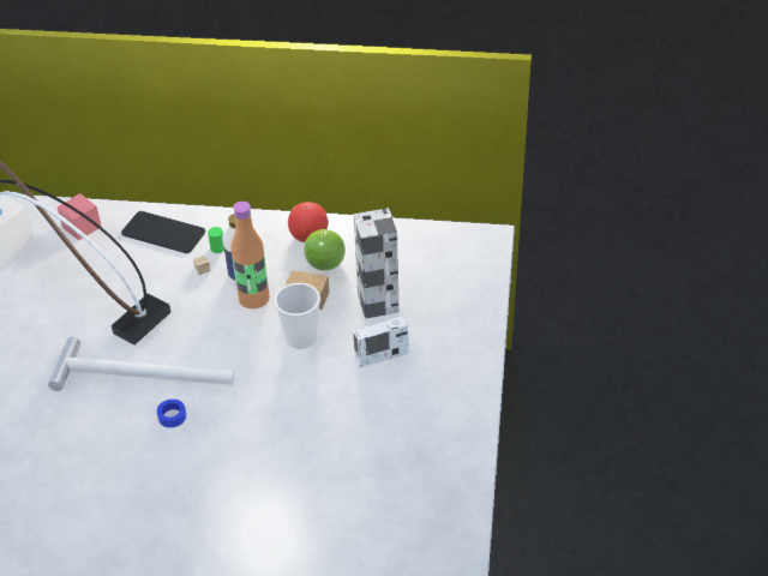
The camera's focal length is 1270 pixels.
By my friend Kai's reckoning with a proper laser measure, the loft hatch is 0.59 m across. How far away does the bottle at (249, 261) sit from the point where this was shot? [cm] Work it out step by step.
Physical span: about 5.7 cm
Endpoints: (232, 257), (263, 253)
Apparent span = sqrt((263 - 232)^2 + (257 - 253)^2) = 31 px
Depth = focal length * physical span / apparent span = 1270 * 5.7 / 31 = 233.5 cm
